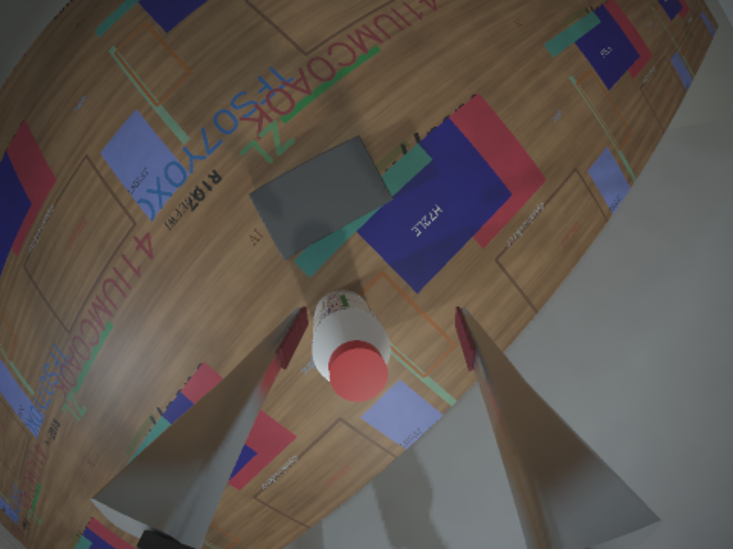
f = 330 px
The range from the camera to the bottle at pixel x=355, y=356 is 6.4 in.
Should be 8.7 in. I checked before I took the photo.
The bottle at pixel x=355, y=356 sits 8.7 in from the camera.
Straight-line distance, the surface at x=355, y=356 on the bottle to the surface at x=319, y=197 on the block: 6.4 in.
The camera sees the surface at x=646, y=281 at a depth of 27.1 in.
